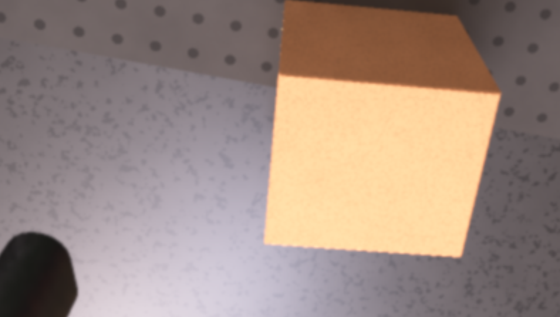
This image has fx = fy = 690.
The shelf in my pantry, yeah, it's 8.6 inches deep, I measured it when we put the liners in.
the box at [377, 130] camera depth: 11.1 inches
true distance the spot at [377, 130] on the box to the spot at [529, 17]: 5.1 inches
